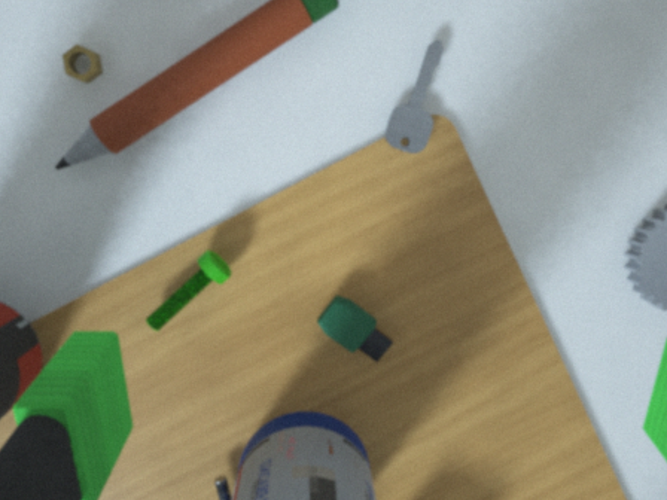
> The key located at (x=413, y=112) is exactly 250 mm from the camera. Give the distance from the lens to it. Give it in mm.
250 mm from the camera.
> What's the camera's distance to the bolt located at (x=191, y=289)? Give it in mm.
That's 252 mm.
